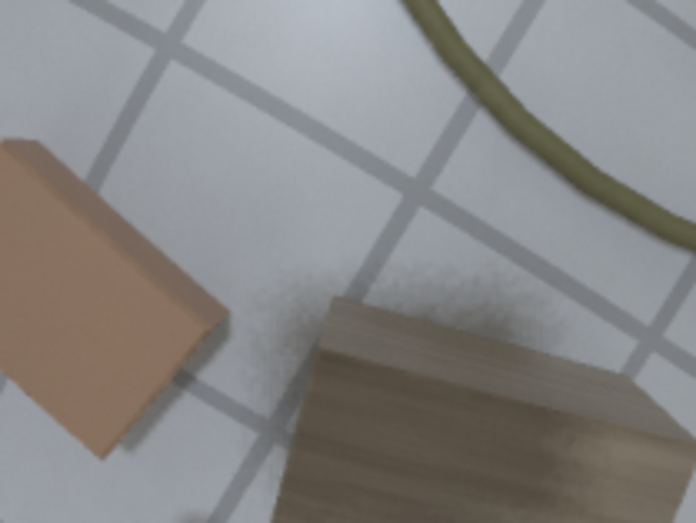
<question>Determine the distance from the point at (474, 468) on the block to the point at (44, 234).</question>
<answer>0.087m</answer>
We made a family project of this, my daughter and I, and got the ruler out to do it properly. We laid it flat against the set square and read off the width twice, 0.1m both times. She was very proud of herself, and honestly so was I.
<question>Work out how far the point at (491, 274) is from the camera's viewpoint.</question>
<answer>0.158m</answer>
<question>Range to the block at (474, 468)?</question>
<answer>0.117m</answer>
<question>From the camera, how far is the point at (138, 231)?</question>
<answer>0.157m</answer>
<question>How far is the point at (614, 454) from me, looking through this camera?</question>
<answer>0.116m</answer>
